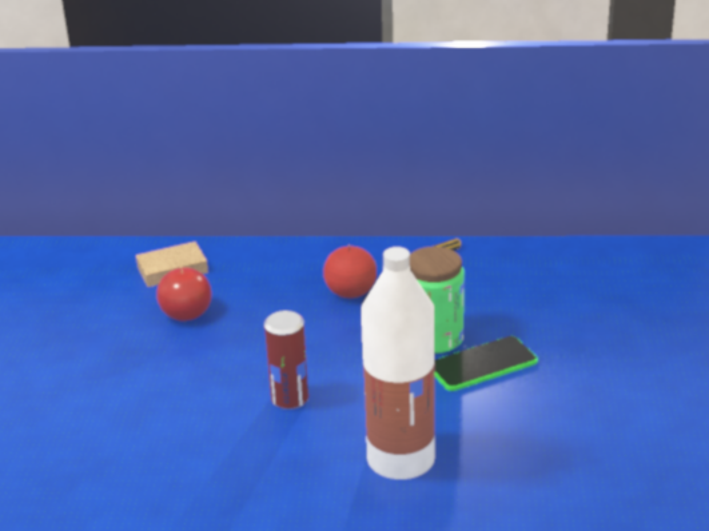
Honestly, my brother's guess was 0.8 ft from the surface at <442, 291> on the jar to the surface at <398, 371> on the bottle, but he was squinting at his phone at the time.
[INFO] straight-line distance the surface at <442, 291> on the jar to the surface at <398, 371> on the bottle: 0.9 ft
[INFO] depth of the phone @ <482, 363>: 5.9 ft
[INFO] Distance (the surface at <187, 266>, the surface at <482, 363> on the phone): 1.7 ft
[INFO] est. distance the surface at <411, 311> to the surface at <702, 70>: 2.9 ft
